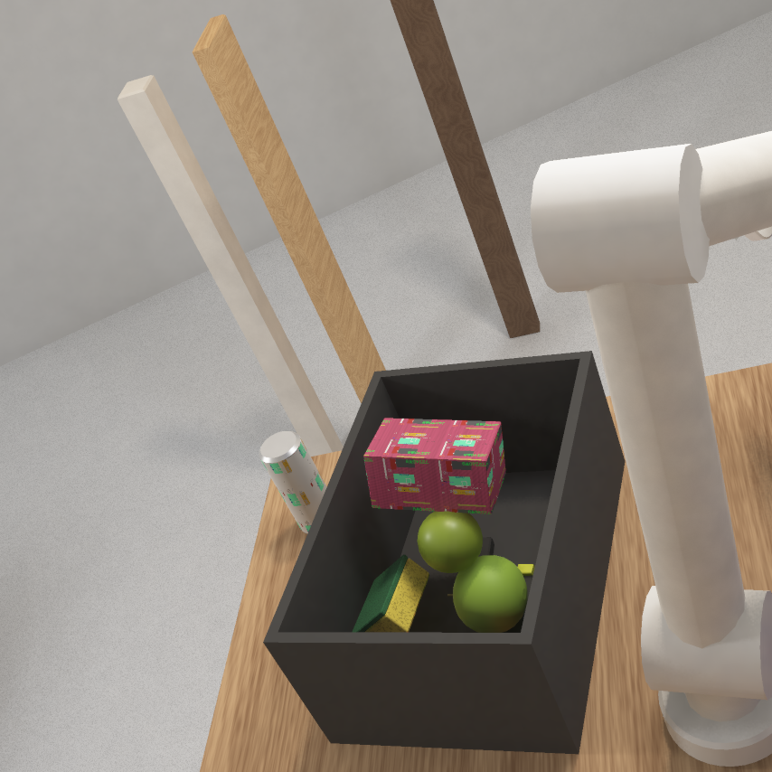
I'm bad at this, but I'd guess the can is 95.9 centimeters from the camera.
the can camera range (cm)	131.5
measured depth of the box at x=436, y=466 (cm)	110.8
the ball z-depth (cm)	111.2
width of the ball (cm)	6.4
